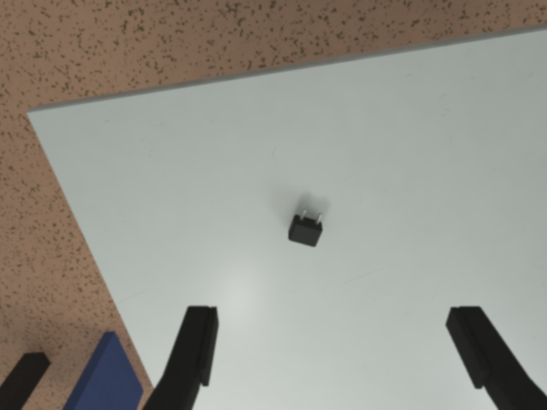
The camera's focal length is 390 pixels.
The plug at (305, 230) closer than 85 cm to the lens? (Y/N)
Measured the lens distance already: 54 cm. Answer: Y.
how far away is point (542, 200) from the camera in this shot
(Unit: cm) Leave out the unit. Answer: 53
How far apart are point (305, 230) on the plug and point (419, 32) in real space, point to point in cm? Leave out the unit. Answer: 98
